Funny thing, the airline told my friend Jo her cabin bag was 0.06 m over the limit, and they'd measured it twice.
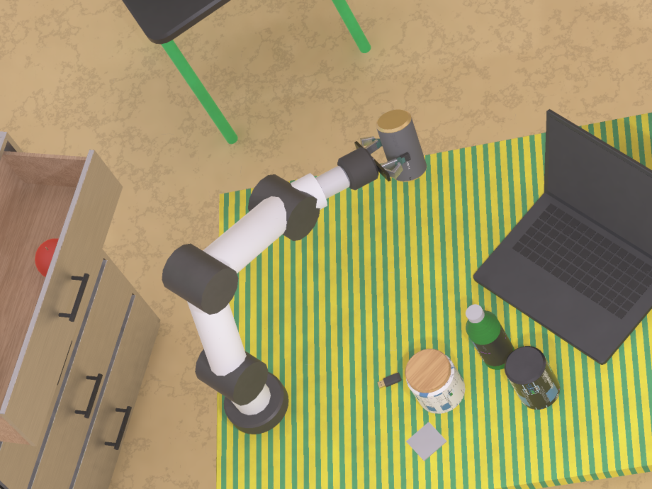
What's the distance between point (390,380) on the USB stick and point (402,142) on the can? Straight line: 0.43 m.
